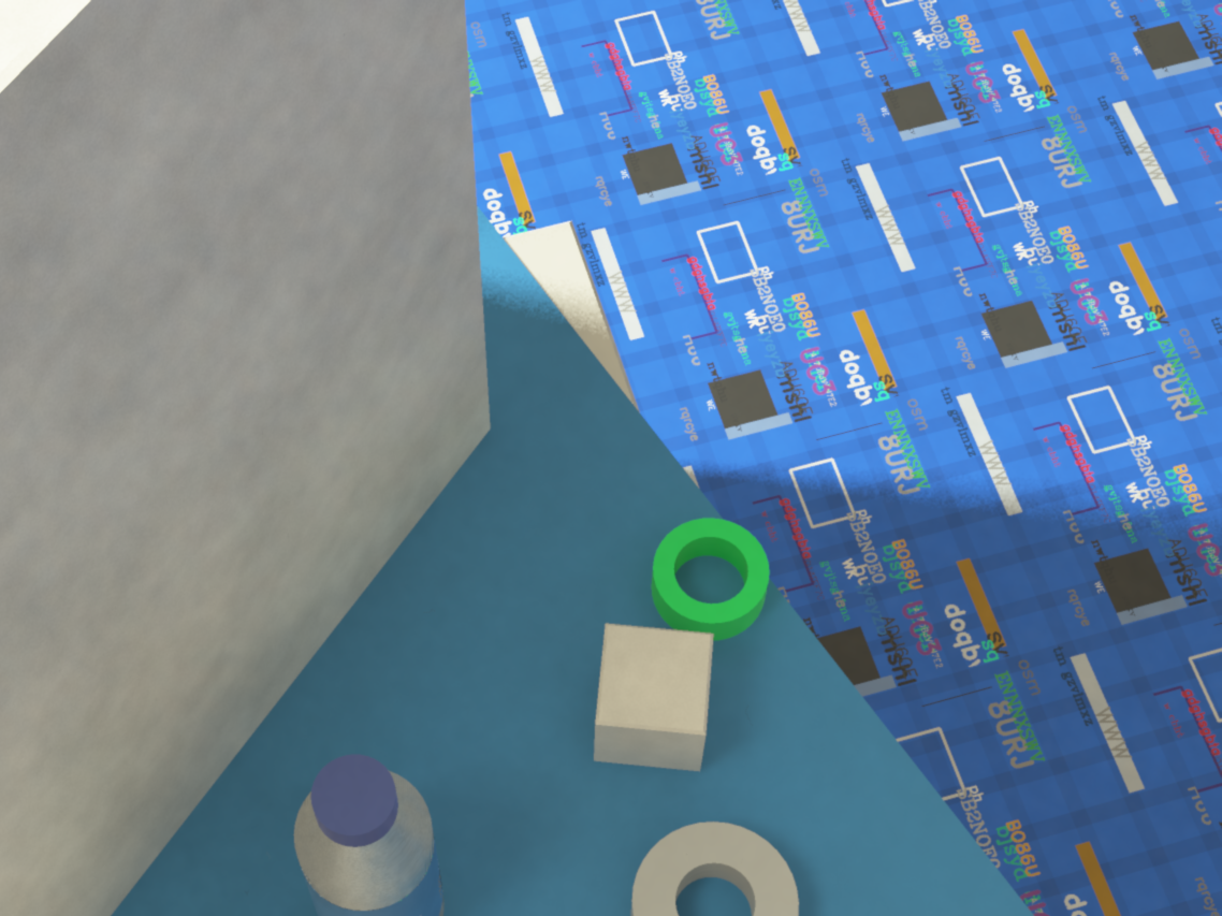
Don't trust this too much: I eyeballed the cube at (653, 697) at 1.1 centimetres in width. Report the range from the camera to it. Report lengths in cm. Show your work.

Actual size ~ 4.5 cm
Edge pixels: (598, 691), (708, 702)
Size in pixels = sqrt((708 - 598)**2 + (702 - 691)**2) = 111 px
Focal length ~ 2150 px
Distance = focal length * actual size / size in pixels = 2150 * 4.5 / 111 = 87.2 cm
